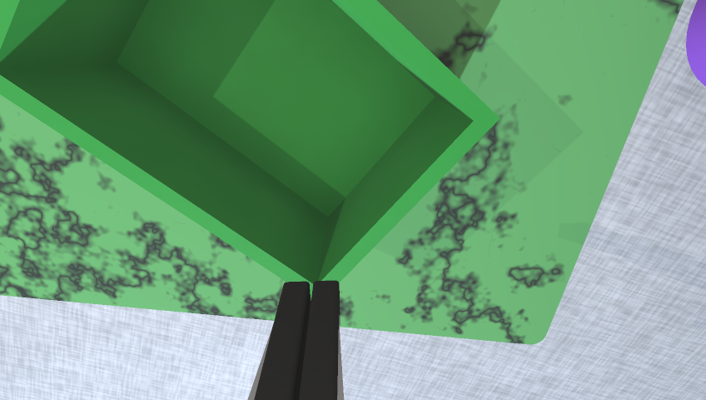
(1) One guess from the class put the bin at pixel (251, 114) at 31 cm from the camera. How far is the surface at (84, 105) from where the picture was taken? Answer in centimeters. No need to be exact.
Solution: 17
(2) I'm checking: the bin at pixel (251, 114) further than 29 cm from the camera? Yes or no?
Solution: No.
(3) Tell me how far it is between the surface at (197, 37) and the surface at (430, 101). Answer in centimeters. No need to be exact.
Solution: 15
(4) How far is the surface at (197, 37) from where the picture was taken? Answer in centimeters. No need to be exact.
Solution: 22
